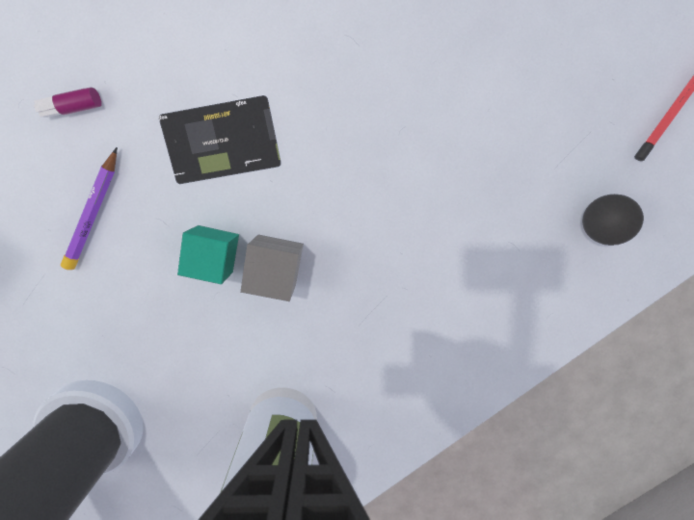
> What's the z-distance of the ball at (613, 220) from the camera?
Approx. 29.6 cm
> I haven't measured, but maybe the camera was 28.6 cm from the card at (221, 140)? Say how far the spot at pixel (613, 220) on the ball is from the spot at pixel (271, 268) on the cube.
Approx. 25.5 cm
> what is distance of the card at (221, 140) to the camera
Approx. 31.5 cm
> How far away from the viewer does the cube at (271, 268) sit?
Approx. 30.2 cm
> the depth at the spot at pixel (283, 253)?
Approx. 30 cm
